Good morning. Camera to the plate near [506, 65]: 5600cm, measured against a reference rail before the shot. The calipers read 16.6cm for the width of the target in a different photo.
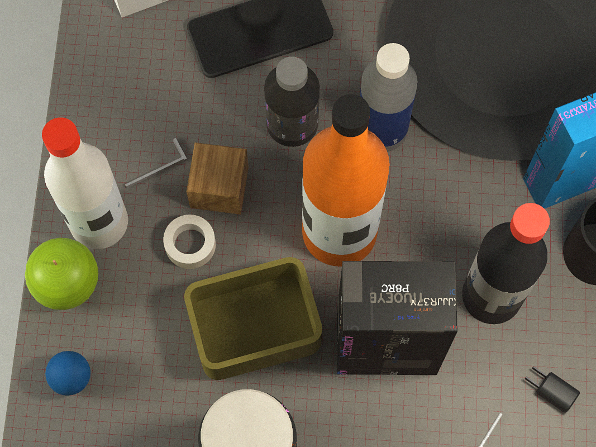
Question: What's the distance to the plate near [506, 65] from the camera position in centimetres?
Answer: That 5600cm doesn't fit this picture. I'd estimate 138.3cm.

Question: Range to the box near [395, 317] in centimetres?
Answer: 111.8cm

